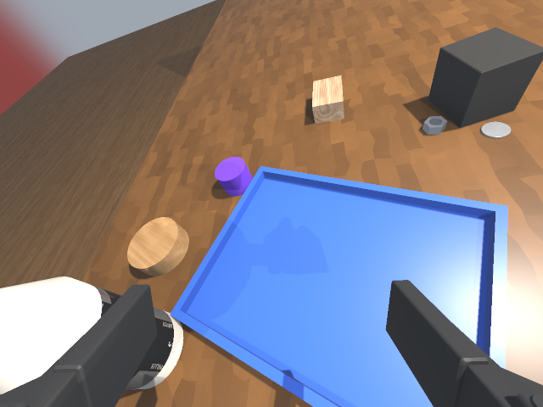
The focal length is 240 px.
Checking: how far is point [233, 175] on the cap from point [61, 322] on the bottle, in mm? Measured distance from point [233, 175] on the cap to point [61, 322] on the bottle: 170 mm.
170

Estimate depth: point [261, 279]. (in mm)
202

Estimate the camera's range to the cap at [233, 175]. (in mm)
250

